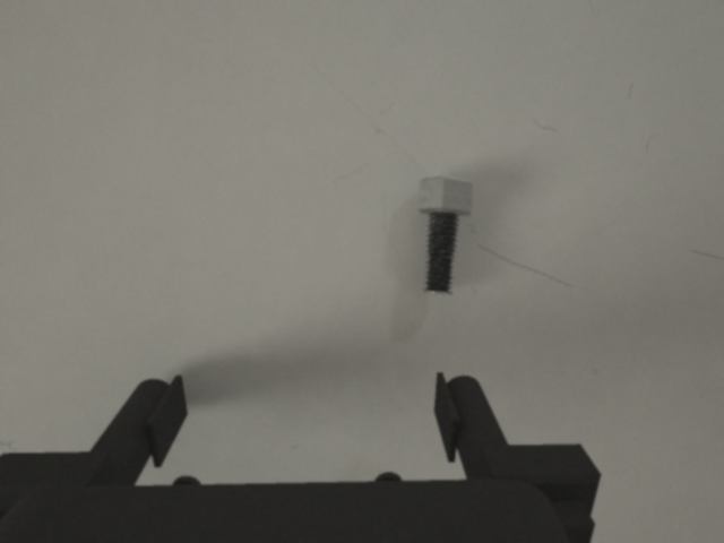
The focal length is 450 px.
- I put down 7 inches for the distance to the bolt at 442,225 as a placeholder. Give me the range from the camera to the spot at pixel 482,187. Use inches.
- The distance from the camera to the spot at pixel 482,187 is 6 inches.
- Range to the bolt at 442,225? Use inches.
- In camera coordinates, the bolt at 442,225 has a depth of 5 inches.
